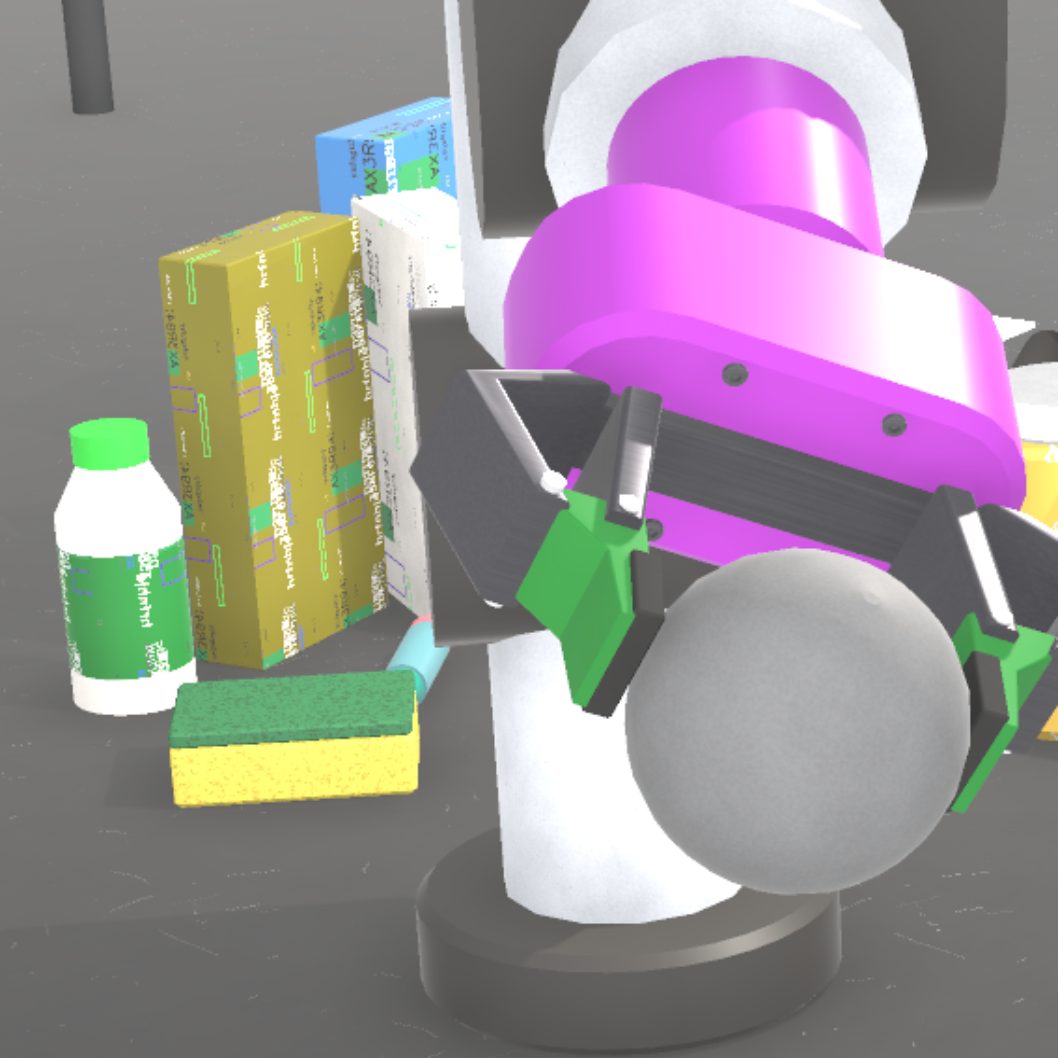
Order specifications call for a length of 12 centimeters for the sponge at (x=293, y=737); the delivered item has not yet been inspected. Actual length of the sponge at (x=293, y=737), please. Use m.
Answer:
0.09
